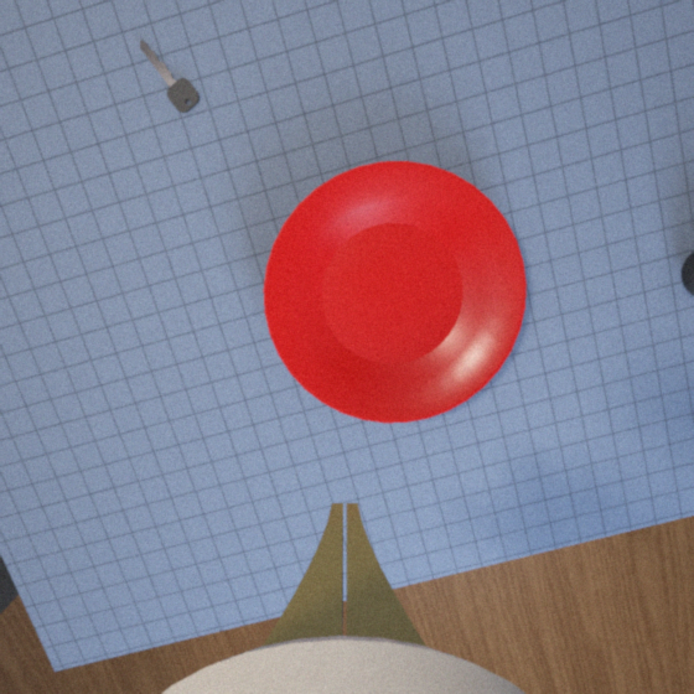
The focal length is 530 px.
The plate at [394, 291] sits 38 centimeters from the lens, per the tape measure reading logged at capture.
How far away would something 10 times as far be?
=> 380 centimeters
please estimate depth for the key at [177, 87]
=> Roughly 35.4 centimeters
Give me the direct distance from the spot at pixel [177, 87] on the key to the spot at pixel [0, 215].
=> Roughly 15.6 centimeters
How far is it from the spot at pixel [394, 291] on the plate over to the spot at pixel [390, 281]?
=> Roughly 0.8 centimeters
